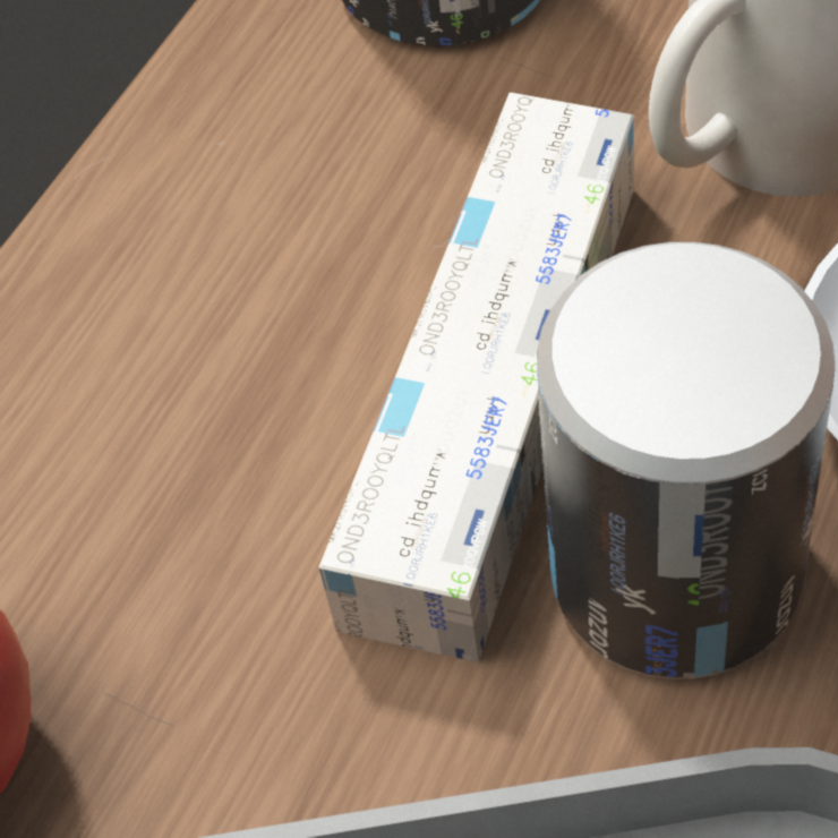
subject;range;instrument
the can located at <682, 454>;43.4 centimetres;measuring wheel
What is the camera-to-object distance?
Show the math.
Distance = 43.4 cm (from the question)
So the depth is 43.4 cm.
